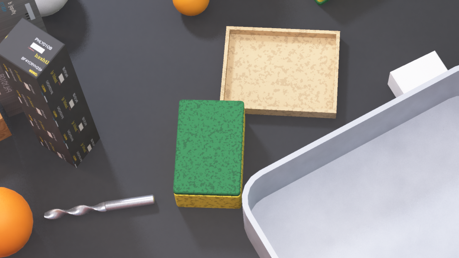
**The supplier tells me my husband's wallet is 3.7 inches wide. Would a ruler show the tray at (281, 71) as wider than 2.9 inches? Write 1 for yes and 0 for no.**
1

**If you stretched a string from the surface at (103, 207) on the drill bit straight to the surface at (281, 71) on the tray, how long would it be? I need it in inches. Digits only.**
8.9

